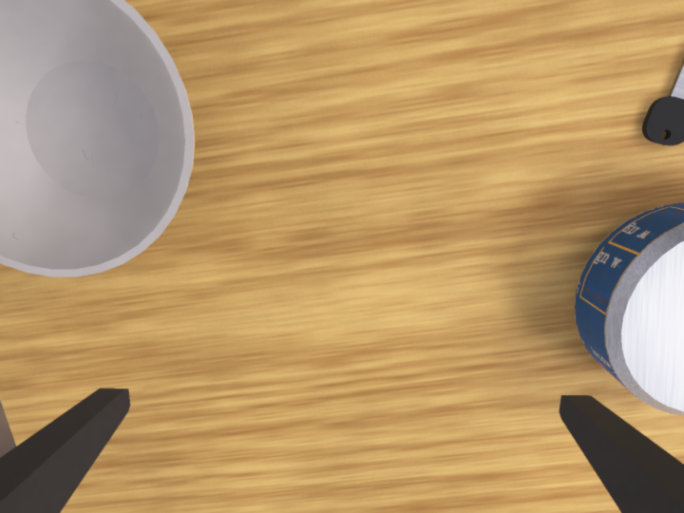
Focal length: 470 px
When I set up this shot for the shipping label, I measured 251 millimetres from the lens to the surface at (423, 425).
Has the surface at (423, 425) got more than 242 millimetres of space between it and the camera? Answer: yes
